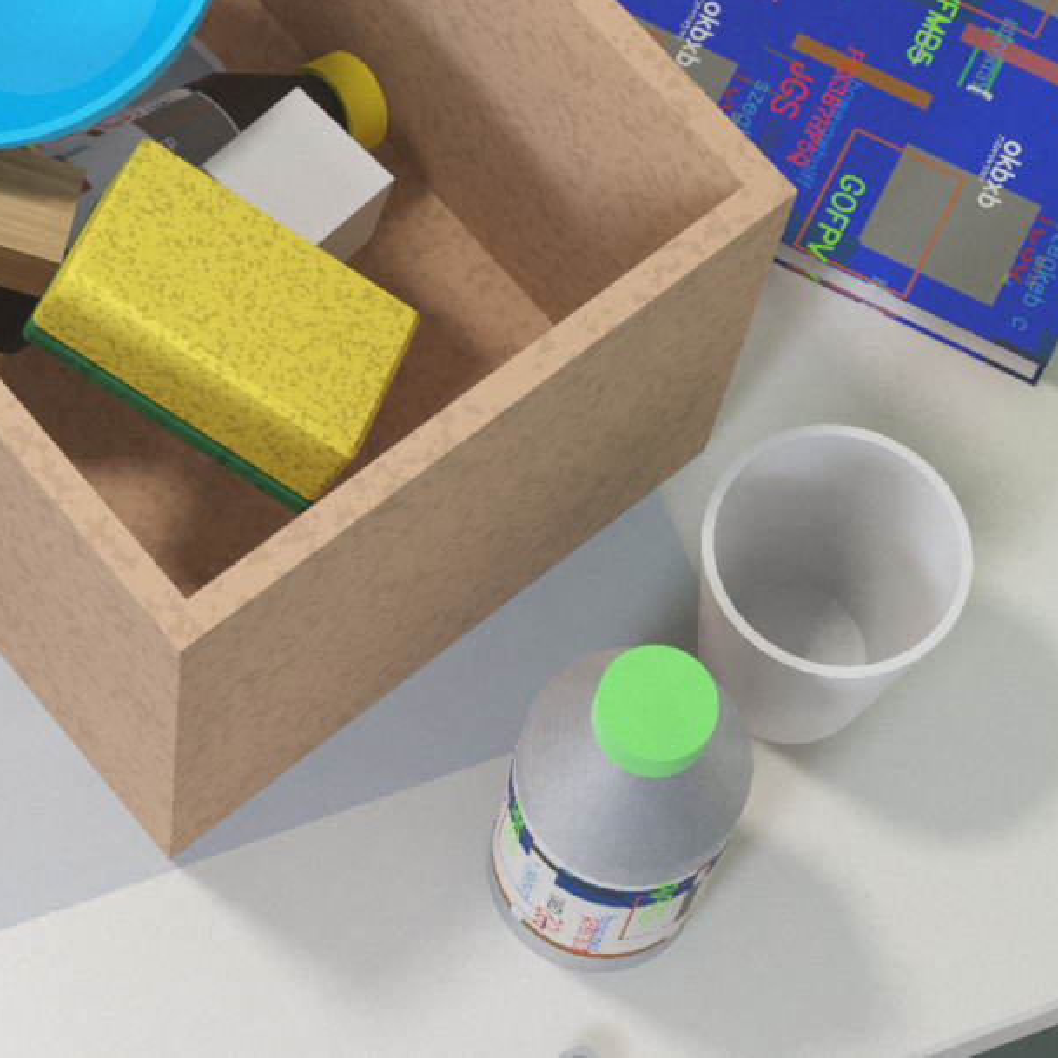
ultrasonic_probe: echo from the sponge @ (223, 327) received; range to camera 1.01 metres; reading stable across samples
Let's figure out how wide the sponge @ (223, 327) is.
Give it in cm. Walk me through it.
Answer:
Distance from the camera = 101.0 cm (your figure)
Opposite edges: (163, 426), (289, 230)
Span in pixels = √((289 - 163)² + (426 - 230)²) = 233 px
Focal length ≈ 3890 px
Actual span = distance from the camera · span in pixels / focal length = 101.0 · 233 / 3890 = 6.0 cm
